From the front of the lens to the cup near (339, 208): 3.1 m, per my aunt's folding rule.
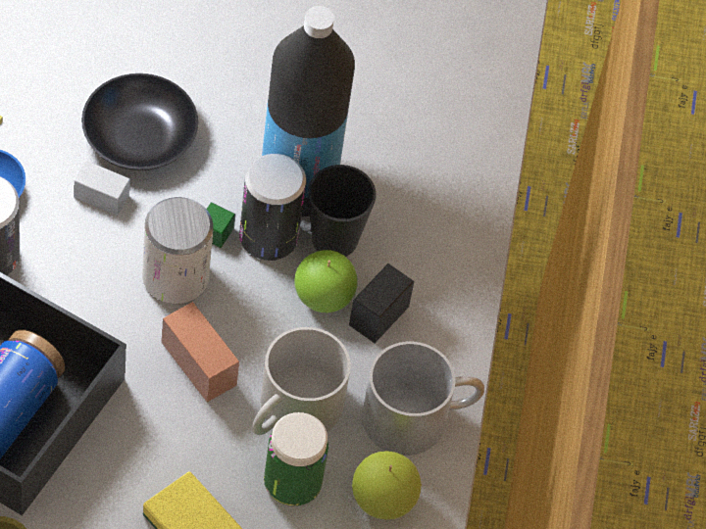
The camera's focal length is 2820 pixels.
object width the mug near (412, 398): 0.12 m
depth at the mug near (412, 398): 3.01 m
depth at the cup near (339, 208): 3.1 m
